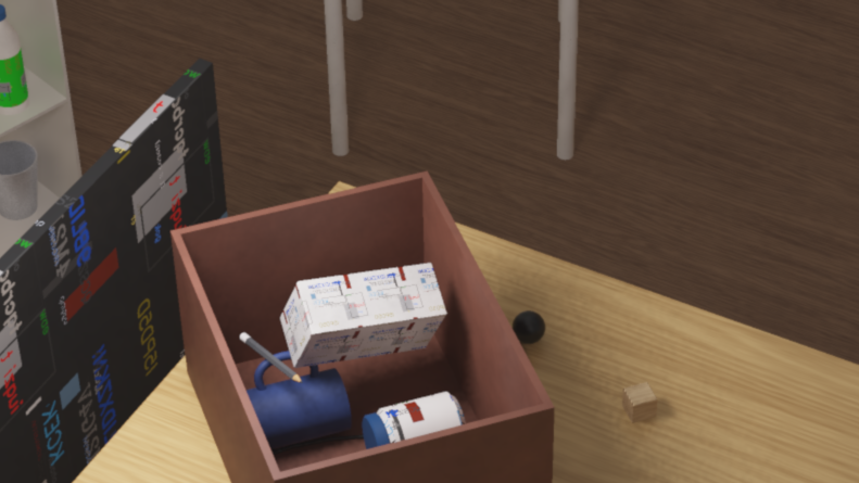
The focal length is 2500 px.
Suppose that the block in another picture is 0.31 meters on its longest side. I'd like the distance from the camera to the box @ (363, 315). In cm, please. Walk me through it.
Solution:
True span ≈ 17.9 cm
Edge pixels: (282, 327), (442, 302)
Span in pixels = √((442 − 282)² + (327 − 302)²) = 162 px
Distance = focal length × true span / span in pixels = 2500 × 17.9 / 162 = 276.2 cm
